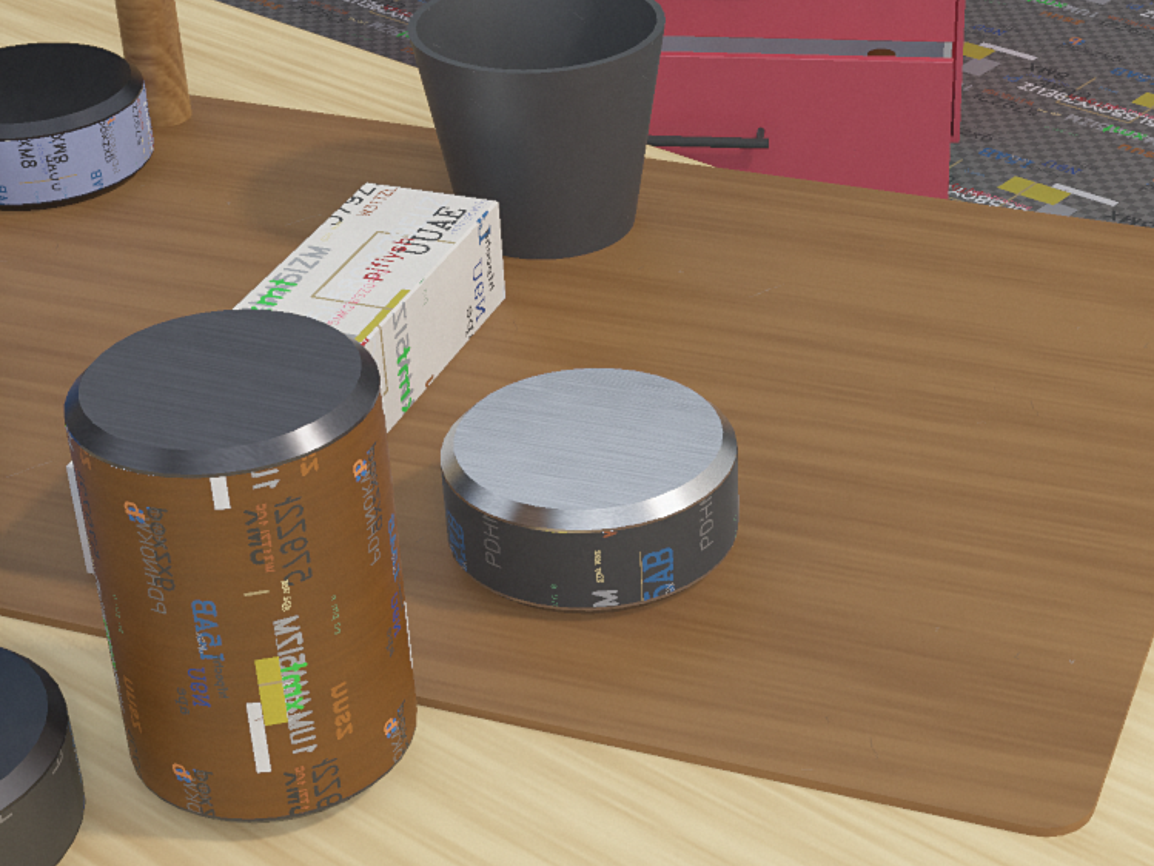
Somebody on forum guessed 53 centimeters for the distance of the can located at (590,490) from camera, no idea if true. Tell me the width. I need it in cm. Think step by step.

Distance ≈ 67.3 cm
Edge pixels: (444, 490), (737, 490)
Apparent size = 737 - 444 = 293 px
Focal length ≈ 2400 px
Actual size = distance × apparent size / focal length = 67.3 × 293 / 2400 = 8.2 cm
